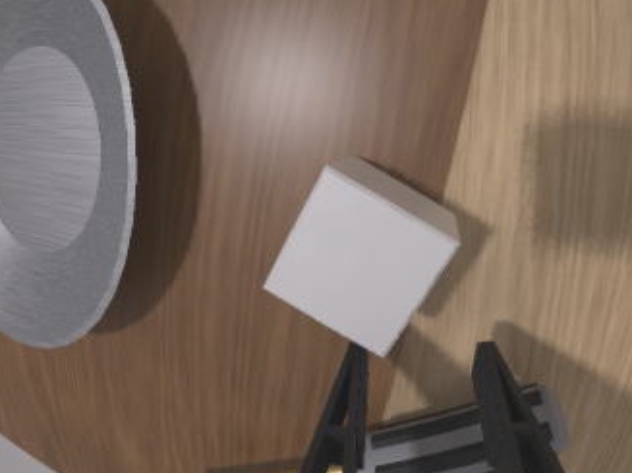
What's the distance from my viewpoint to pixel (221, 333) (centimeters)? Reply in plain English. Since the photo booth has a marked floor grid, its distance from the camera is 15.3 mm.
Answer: It looks closer to 15.3 cm, so I'd double-check that 15.3 mm.
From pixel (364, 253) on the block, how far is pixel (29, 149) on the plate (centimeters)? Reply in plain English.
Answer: Straight line: 14.6 cm.
